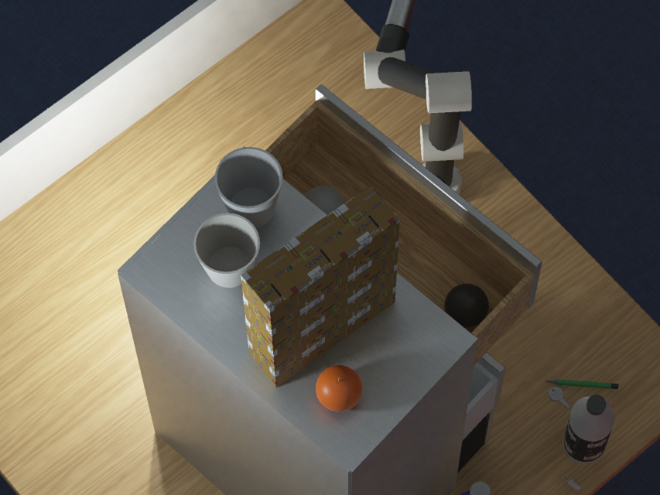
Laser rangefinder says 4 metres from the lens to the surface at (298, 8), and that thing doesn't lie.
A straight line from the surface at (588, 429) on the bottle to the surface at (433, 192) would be 0.58 metres long.
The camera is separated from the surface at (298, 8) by 4 metres.
